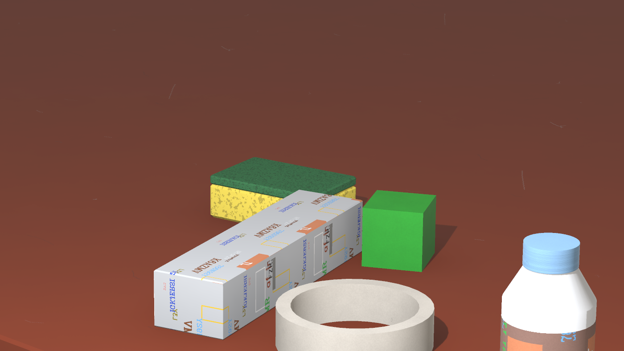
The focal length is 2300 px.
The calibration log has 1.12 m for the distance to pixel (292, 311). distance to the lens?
1.12 m
